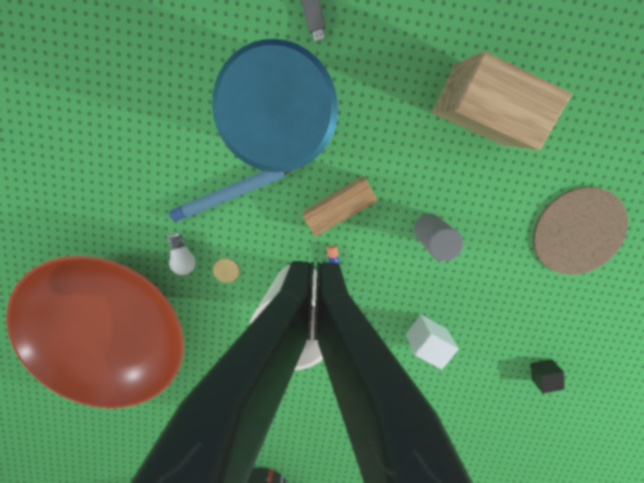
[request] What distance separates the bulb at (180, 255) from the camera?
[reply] Estimated at 13.2 inches.
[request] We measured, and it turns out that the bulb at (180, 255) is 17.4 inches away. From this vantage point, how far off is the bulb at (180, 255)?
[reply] Depth: 17.4 inches.
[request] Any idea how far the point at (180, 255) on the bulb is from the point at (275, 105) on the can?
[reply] 9.6 inches
